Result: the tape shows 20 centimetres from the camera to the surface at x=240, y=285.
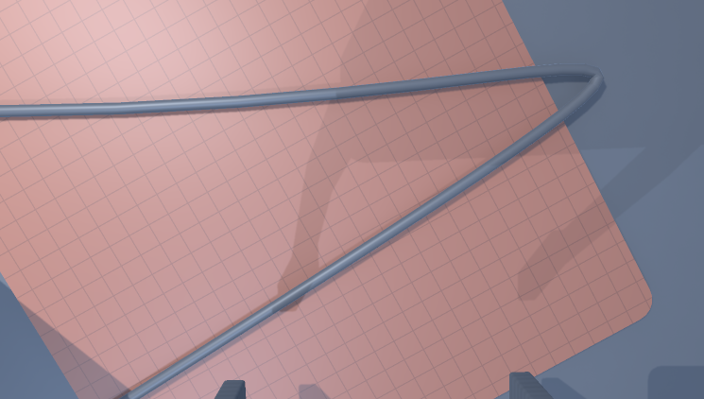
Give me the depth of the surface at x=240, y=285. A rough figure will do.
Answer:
20 centimetres
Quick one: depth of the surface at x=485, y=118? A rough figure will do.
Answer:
approximately 20 centimetres
